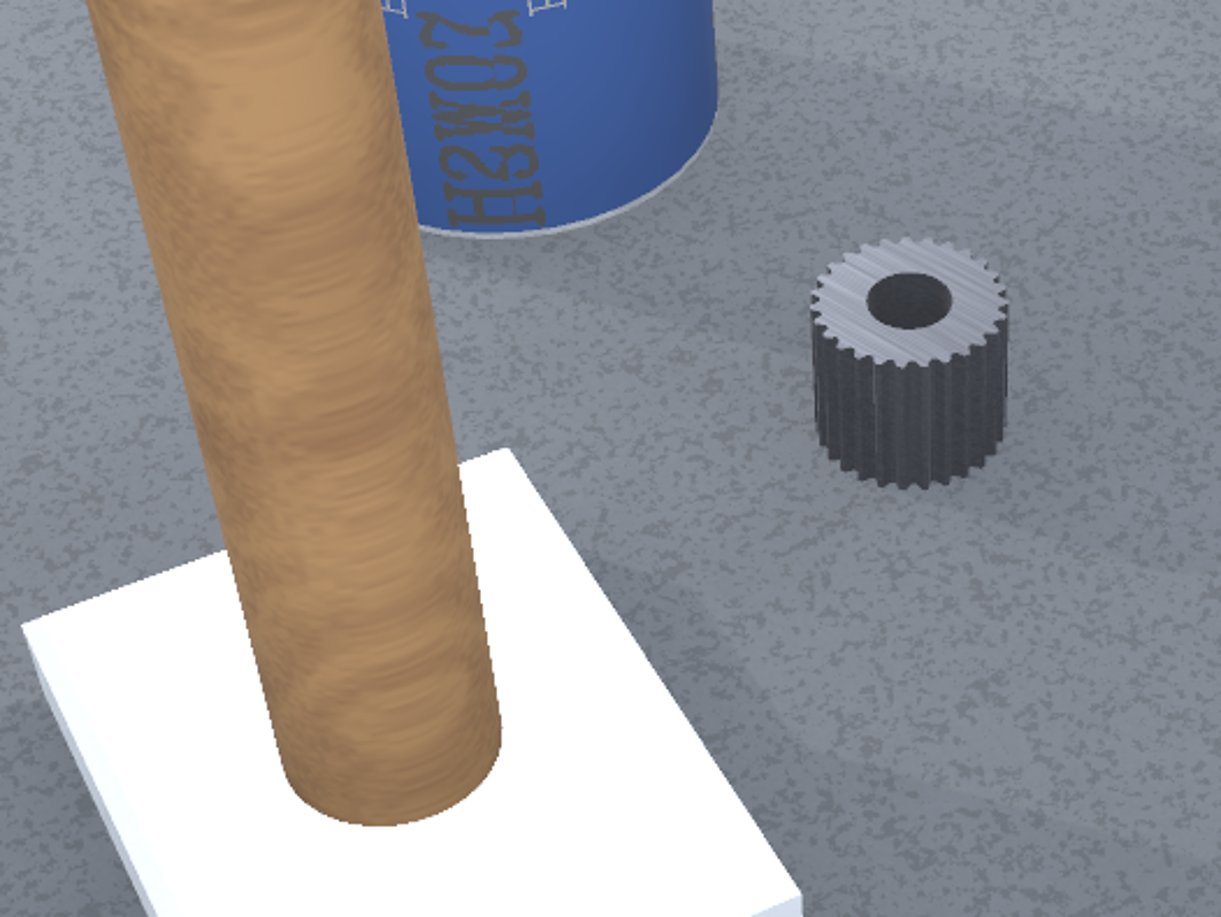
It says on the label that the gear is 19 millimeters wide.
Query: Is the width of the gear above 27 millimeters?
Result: nope
